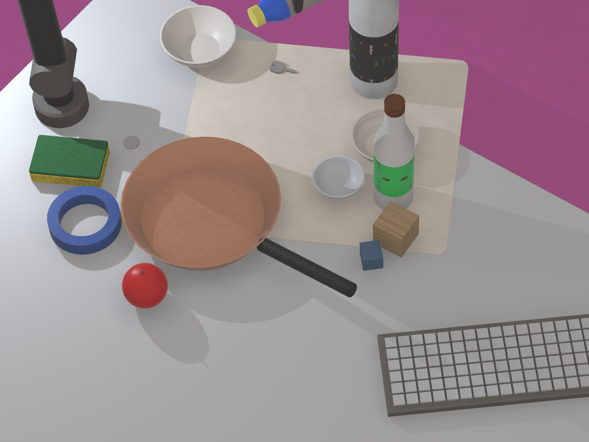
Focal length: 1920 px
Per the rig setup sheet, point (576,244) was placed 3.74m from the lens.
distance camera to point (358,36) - 3.81m
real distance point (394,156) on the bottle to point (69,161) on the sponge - 0.67m
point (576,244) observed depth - 3.74m
